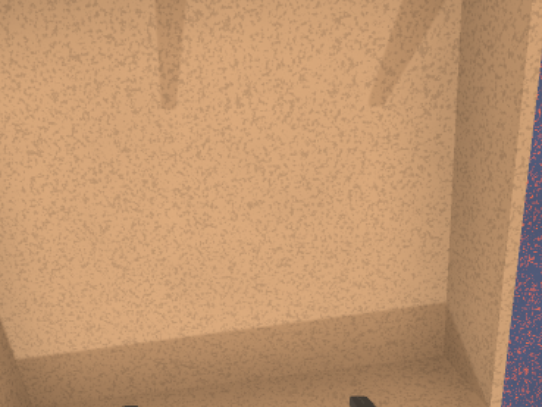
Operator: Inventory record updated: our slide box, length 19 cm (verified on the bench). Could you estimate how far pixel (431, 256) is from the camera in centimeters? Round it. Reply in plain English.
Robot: In camera coordinates, pixel (431, 256) has a depth of 25 cm.
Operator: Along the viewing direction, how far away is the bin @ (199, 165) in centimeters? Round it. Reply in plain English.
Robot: Seen from the camera, the bin @ (199, 165) lies at a depth of 22 cm.
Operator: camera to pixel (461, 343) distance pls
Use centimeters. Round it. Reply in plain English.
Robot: The z-distance from the camera to pixel (461, 343) is 24 cm.
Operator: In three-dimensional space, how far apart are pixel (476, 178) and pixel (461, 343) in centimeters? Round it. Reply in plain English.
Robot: A straight line from pixel (476, 178) to pixel (461, 343) would be 9 cm long.
